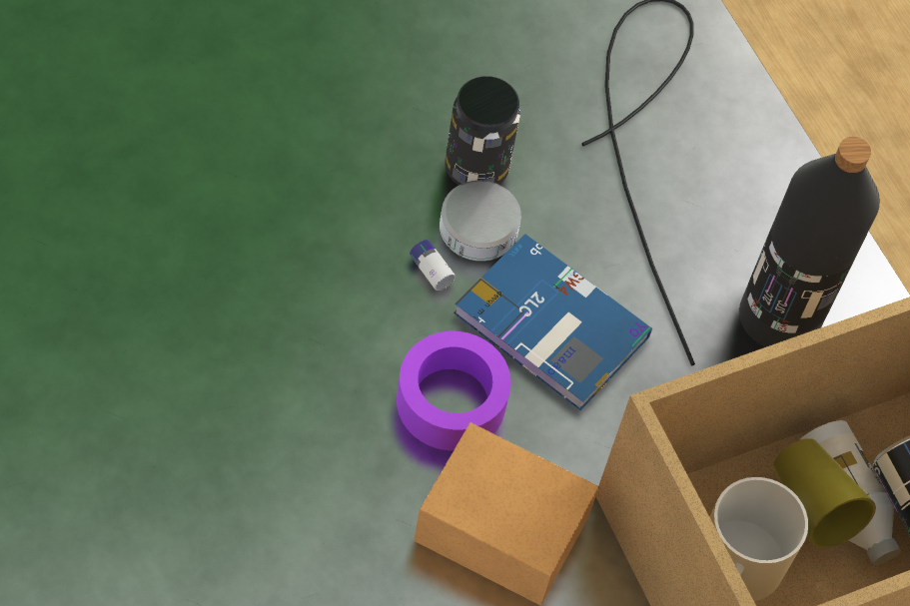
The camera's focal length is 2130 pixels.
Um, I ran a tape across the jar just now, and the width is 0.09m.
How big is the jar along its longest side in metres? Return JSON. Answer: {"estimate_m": 0.15}
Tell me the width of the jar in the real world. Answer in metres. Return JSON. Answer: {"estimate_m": 0.09}
